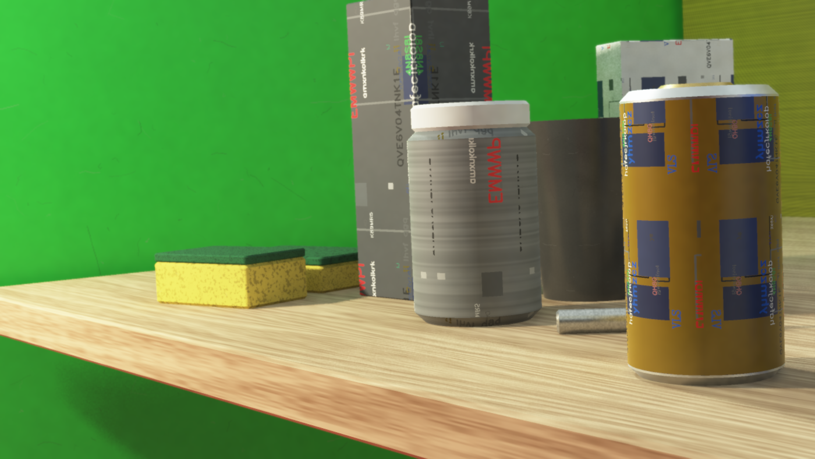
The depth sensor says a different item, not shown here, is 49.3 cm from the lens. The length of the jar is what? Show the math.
Depth ≈ 69.6 cm
Edge pixels: (469, 102), (478, 326)
Size in the image = √((478 - 469)² + (326 - 102)²) = 224 px
Focal length ≈ 1260 px
Actual size = depth · size in the image / focal length = 69.6 · 224 / 1260 = 12.4 cm
